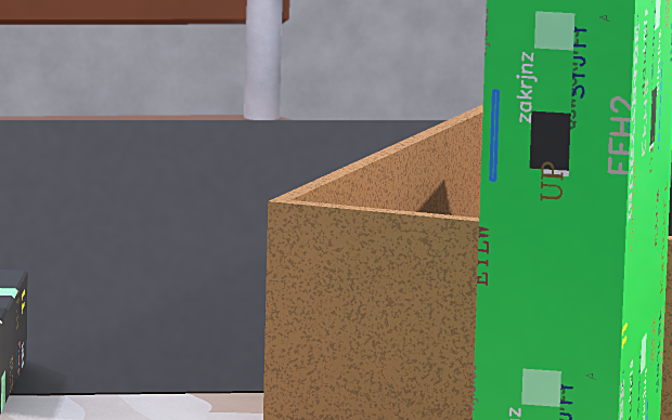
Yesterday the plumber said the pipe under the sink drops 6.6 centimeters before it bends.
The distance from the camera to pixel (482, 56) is 519.1 centimeters.
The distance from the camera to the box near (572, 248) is 108.3 centimeters.
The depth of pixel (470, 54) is 518.8 centimeters.
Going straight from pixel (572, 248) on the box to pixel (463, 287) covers 16.5 centimeters.
